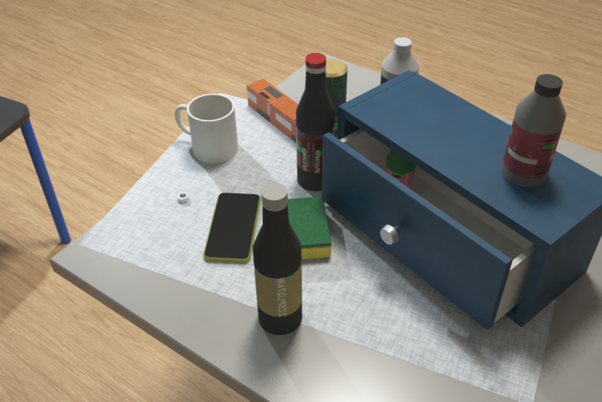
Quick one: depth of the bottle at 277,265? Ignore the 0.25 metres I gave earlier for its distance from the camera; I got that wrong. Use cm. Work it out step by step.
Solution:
Actual size ~ 5.8 cm
Edge pixels: (253, 259), (301, 258)
Apparent size = sqrt((301 - 253)**2 + (259 - 258)**2) = 48 px
Focal length ~ 680 px
Distance = focal length * actual size / apparent size = 680 * 5.8 / 48 = 82.2 cm
